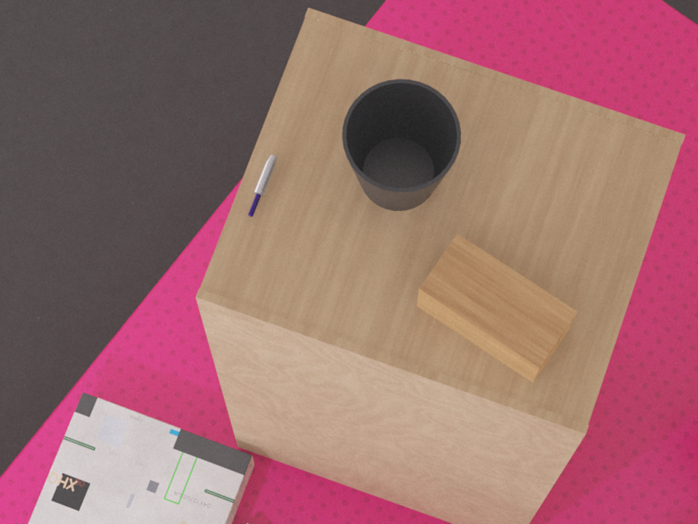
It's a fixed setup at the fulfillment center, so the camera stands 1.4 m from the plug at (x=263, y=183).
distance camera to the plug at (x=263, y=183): 1.4 m
